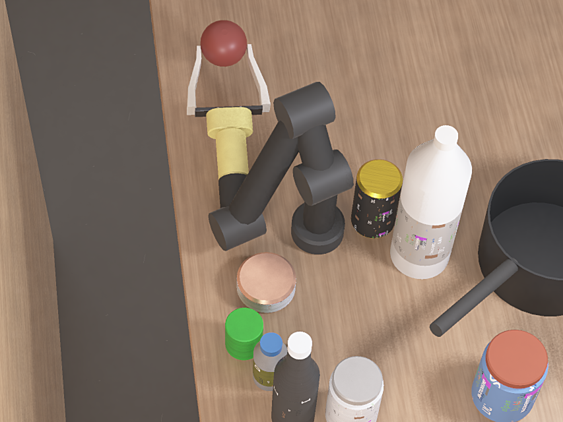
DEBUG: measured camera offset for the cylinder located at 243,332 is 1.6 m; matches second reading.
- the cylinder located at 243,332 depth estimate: 1.6 m
